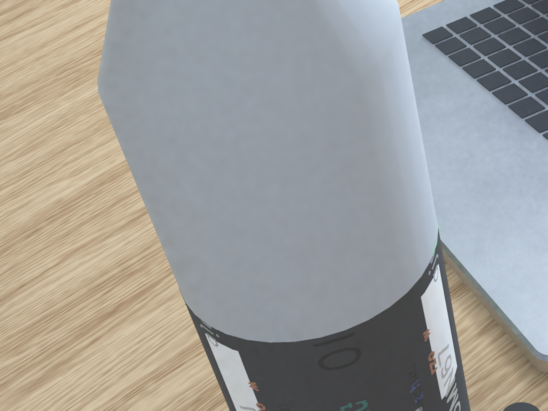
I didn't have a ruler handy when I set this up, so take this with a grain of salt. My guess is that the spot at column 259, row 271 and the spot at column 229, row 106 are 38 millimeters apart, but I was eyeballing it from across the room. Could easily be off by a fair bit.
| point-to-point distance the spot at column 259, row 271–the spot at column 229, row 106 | 54 millimeters |
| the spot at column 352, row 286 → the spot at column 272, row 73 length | 72 millimeters |
